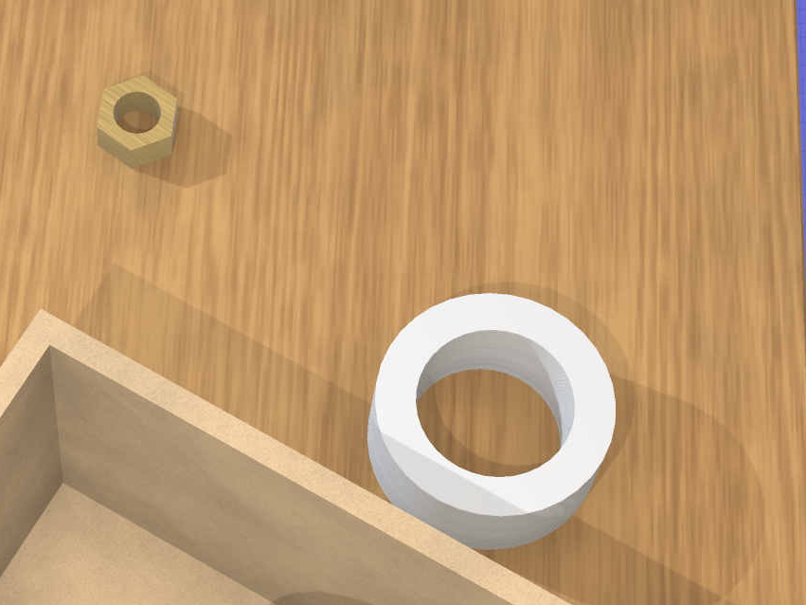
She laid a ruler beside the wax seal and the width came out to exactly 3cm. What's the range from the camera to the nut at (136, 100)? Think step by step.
Real size ~ 3.9 cm
Opposite edges: (98, 115), (174, 127)
Size in the image = sqrt((174 - 98)**2 + (127 - 115)**2) = 77 px
Focal length ~ 2520 px
Depth = focal length * real size / size in the image = 2520 * 3.9 / 77 = 127.6 cm
